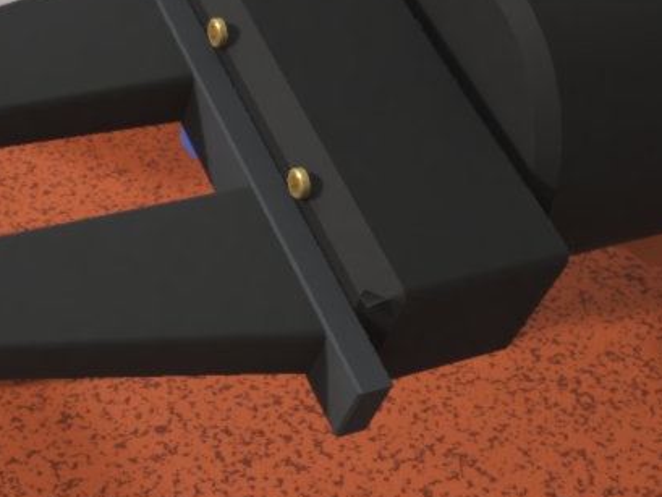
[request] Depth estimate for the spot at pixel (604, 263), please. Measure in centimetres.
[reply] 36.2
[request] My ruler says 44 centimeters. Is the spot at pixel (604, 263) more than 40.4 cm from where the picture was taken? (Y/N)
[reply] Y
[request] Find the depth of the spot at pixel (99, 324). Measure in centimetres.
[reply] 21.8
